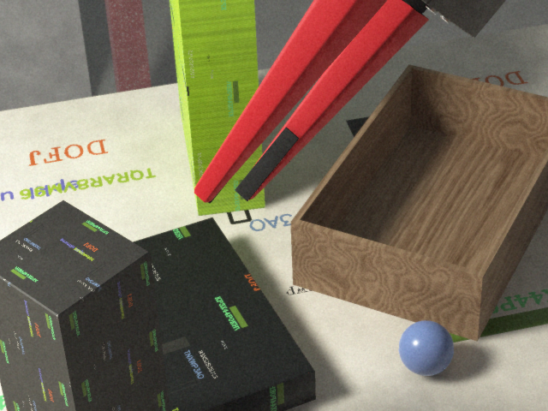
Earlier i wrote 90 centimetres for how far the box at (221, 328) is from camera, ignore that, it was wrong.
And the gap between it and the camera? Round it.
99 centimetres

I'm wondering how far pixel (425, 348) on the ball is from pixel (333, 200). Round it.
18 centimetres

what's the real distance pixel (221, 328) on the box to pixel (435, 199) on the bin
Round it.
25 centimetres

